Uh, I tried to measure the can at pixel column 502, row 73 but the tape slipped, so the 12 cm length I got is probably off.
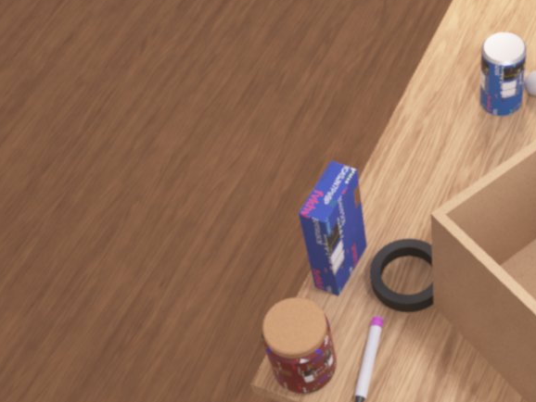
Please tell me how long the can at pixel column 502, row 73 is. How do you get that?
Distance from the camera: about 147.8 cm
Edge pixels: (500, 115), (504, 33)
Size in the image = sqrt((504 - 500)^2 + (115 - 33)^2) = 82 px
Focal length: about 980 px
True size = distance from the camera * size in the image / focal length = 147.8 * 82 / 980 = 12.4 cm
